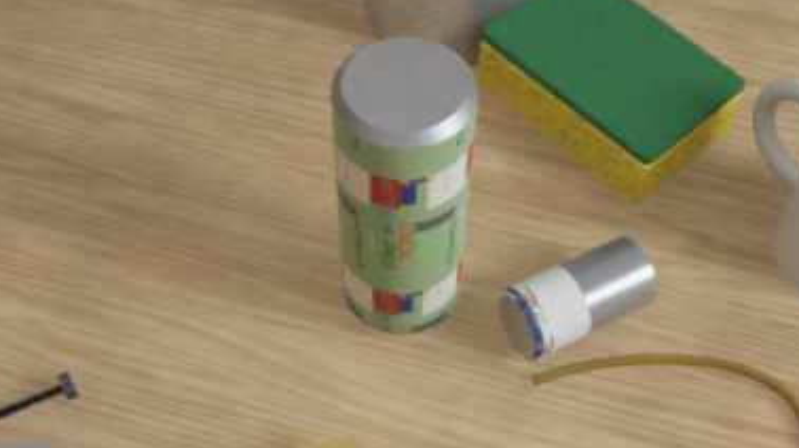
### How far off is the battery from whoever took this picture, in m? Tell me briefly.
0.503 metres, roughly.

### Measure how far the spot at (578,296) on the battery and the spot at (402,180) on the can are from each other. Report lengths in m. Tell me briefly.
Estimated: 0.11 metres.

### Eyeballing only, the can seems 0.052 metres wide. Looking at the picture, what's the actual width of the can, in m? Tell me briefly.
About 0.05 metres across.

